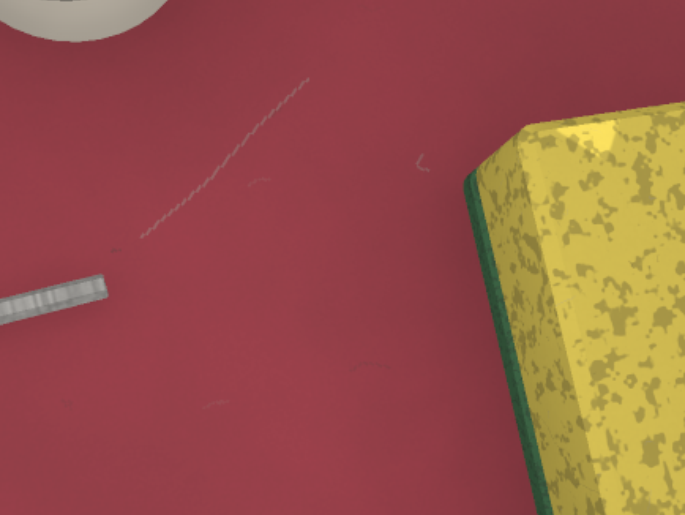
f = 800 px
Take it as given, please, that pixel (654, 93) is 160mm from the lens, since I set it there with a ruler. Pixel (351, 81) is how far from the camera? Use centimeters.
14.7
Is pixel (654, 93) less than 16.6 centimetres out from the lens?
Yes
